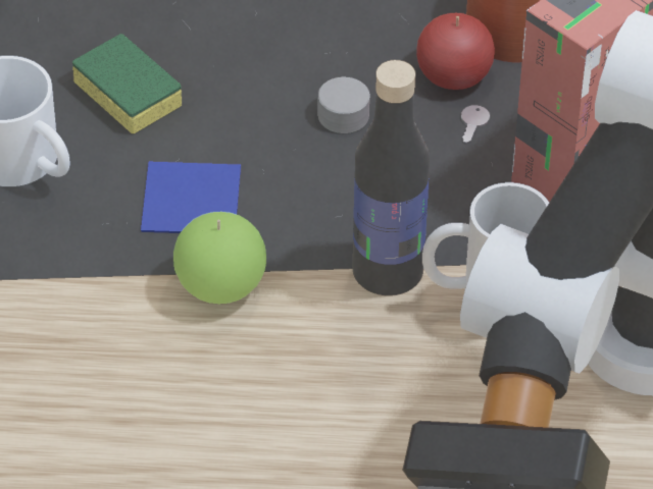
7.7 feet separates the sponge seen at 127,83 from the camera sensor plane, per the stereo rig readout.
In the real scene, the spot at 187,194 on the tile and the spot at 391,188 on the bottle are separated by 0.8 feet, point to point.
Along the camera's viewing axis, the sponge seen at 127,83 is 7.7 feet out.
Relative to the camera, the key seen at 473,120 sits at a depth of 7.7 feet.
